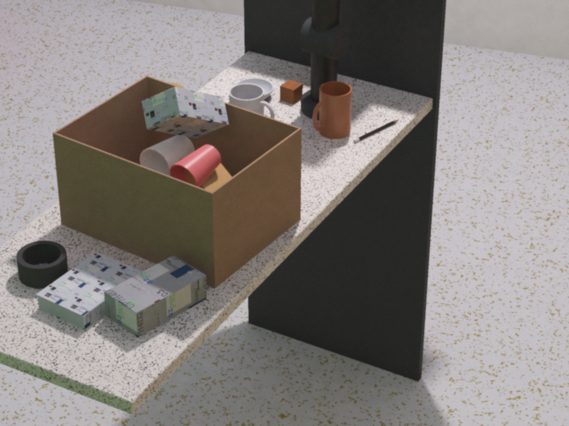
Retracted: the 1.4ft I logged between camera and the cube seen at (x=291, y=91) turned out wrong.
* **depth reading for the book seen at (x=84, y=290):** 9.5ft.
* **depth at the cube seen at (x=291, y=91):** 11.7ft.
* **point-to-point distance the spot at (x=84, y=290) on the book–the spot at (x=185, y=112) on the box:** 1.3ft.
